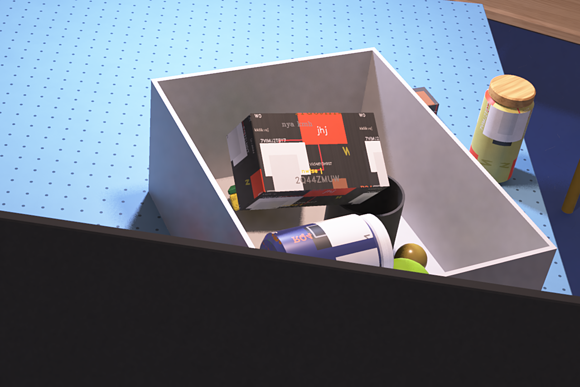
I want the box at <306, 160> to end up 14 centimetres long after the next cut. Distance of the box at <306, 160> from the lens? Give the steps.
Real span: about 16.8 cm
Endpoints: (231, 162), (382, 154)
Apparent span = sqrt((382 - 231)^2 + (162 - 154)^2) = 151 px
Focal length: about 990 px
Distance from the camera = focal length * real span / apparent span = 990 * 16.8 / 151 = 110.1 cm
